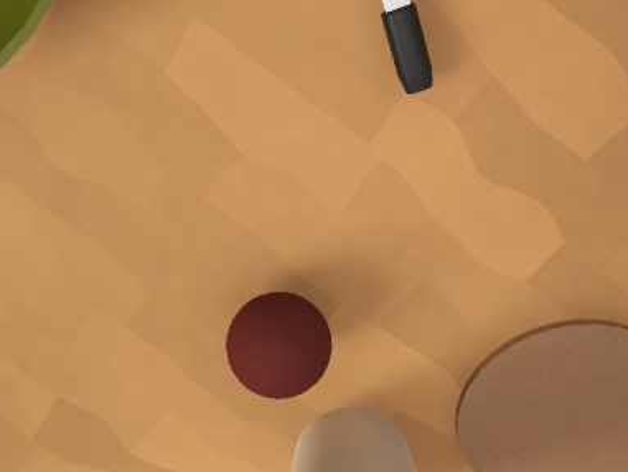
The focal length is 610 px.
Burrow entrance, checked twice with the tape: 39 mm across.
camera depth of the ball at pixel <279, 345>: 210 mm
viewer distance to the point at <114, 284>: 243 mm
